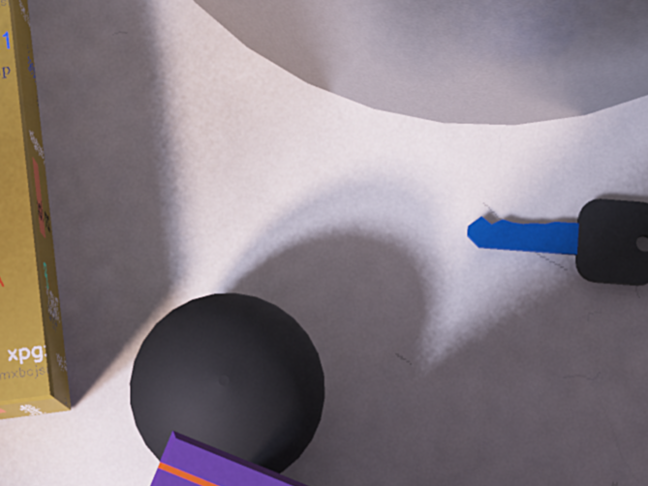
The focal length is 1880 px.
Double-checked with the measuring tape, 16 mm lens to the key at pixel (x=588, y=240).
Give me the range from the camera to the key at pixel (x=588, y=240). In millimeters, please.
Roughly 437 mm. The 16 mm figure must have the wrong number or unit.

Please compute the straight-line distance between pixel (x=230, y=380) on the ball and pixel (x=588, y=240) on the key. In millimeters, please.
98 mm

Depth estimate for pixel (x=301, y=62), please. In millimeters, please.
428 mm

